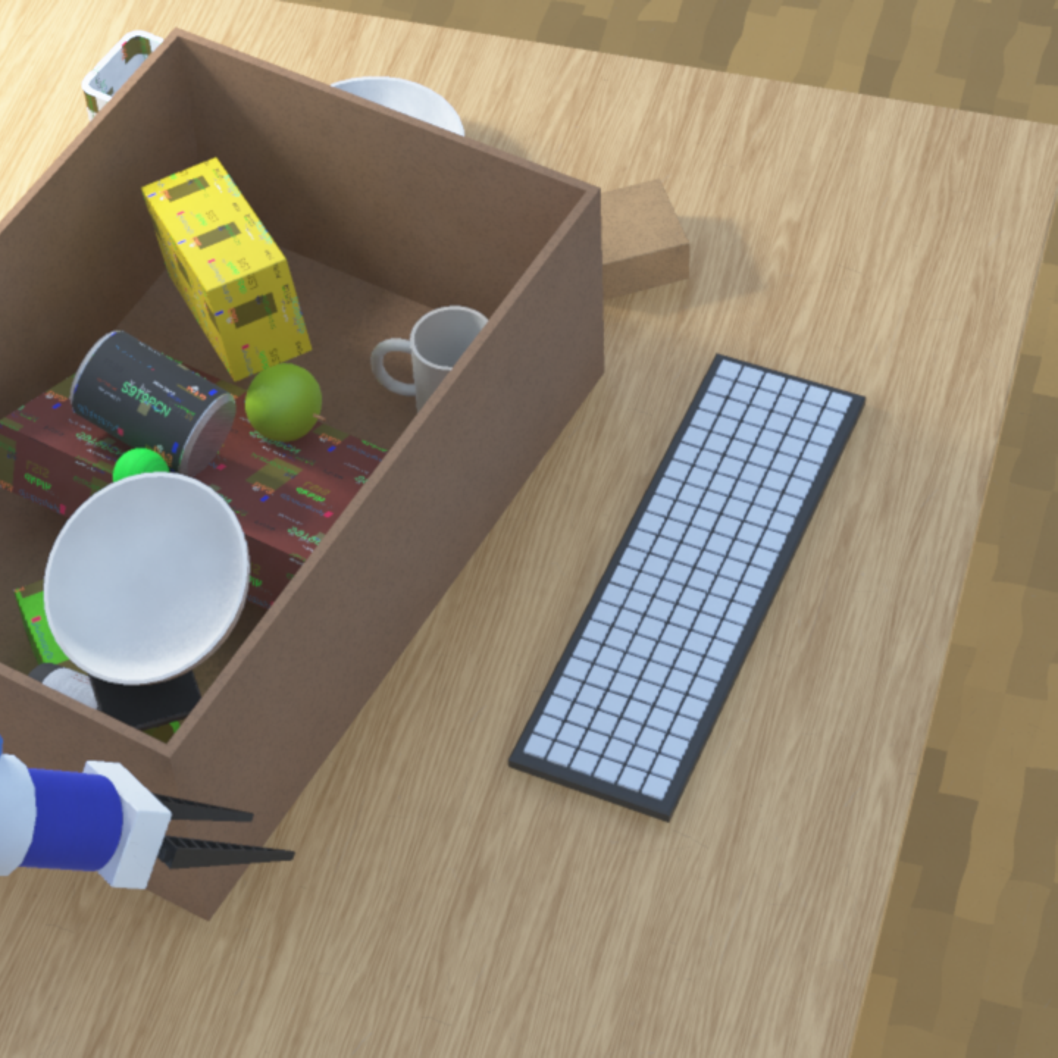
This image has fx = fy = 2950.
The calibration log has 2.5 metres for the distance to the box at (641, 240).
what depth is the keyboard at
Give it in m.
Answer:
approximately 2.31 metres
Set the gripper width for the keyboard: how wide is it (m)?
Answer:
approximately 0.13 metres
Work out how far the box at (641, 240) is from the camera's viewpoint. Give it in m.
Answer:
2.5 metres
